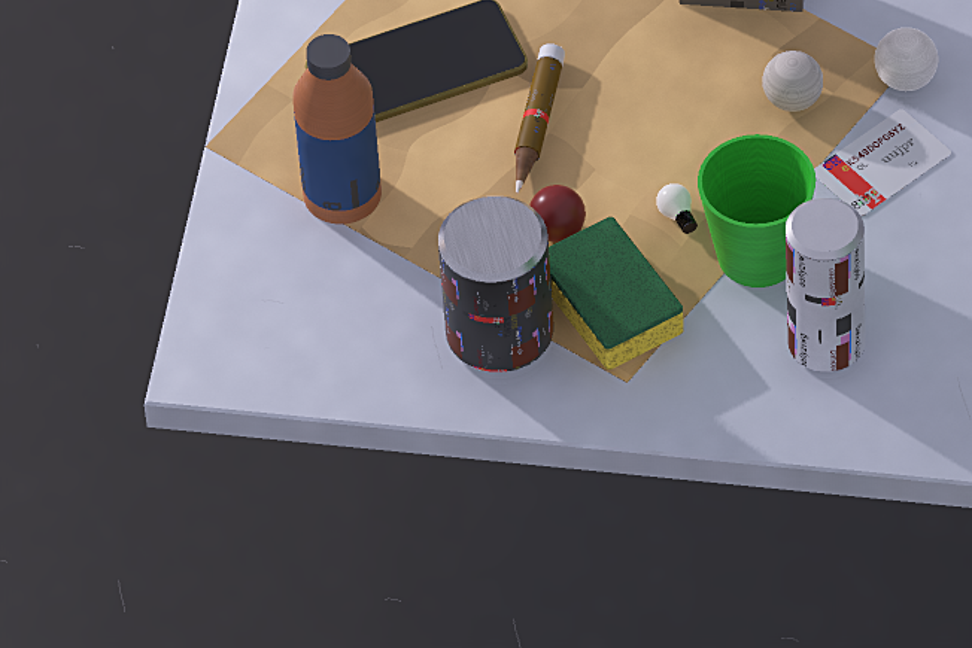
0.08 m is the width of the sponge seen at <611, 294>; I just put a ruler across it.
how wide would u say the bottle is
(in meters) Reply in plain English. The bottle has a width of 0.06 m.
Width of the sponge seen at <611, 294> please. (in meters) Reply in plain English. The physical width of the sponge seen at <611, 294> comes out to 0.08 m.
